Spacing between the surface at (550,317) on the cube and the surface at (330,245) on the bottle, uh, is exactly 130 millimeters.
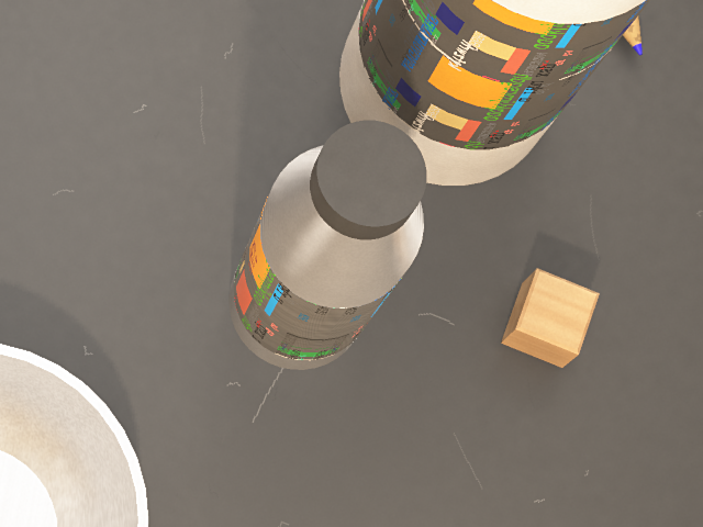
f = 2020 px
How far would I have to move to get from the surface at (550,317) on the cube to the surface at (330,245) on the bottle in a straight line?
The stated value is 130 millimeters.

